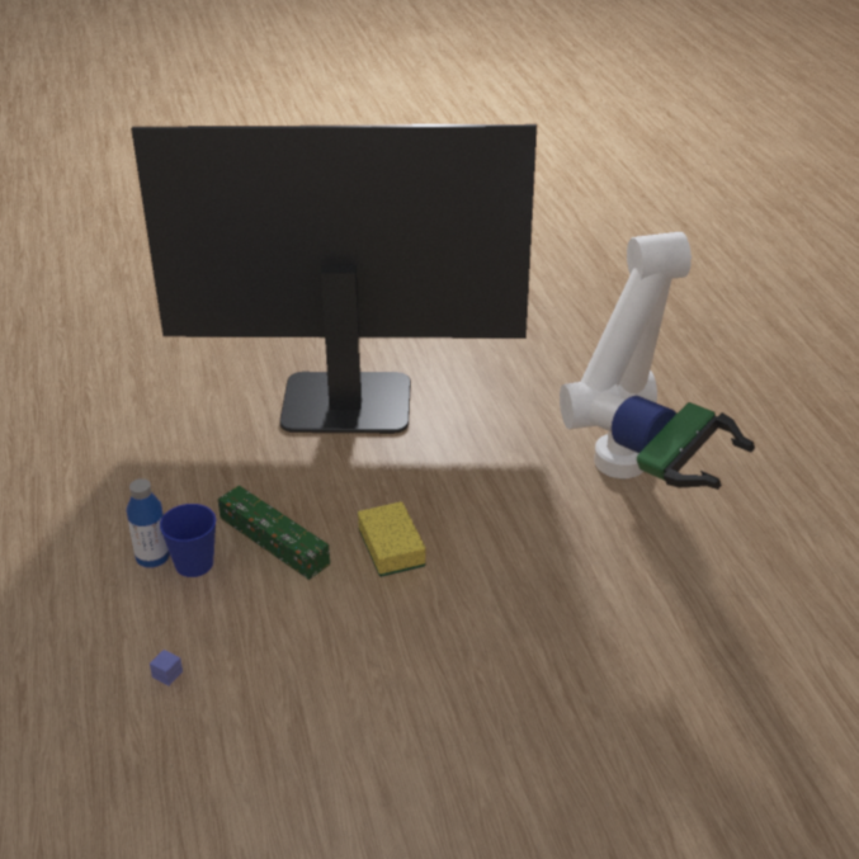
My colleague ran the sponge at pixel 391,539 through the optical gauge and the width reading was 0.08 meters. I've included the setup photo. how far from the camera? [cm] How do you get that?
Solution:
Actual size = 8.0 cm (as stated)
Edges: (368, 549), (415, 528)
Size in the image = sqrt((415 - 368)**2 + (549 - 528)**2) = 51 px
Focal length ~ 1240 px
Distance from the camera = focal length * actual size / size in the image = 1240 * 8.0 / 51 = 194.5 cm
